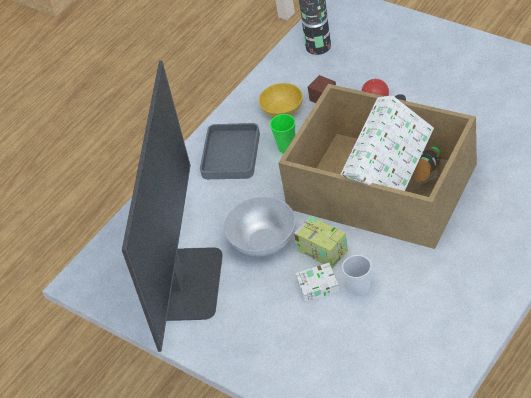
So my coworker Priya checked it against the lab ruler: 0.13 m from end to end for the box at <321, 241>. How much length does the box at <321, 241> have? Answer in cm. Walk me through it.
Actual size ≈ 13.0 cm (given)
There's nothing to calculate: the length is 13.0 cm.
